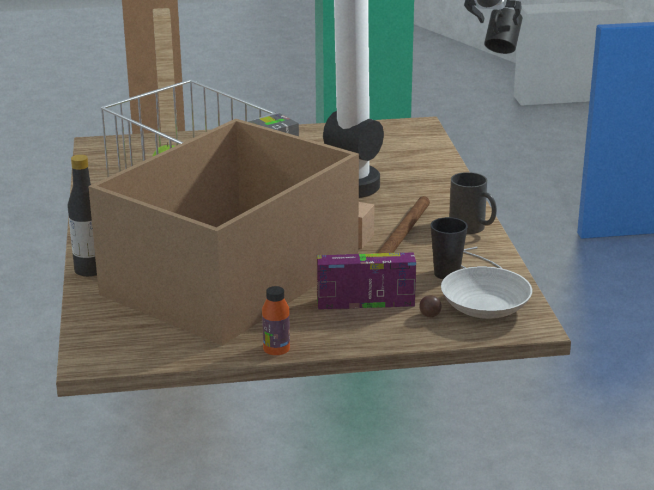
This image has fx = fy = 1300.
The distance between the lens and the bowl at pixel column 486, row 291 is 8 feet.
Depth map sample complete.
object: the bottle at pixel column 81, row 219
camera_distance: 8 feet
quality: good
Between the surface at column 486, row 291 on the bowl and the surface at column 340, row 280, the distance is 1 foot.
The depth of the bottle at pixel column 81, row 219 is 8 feet.
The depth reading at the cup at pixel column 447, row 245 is 8 feet.
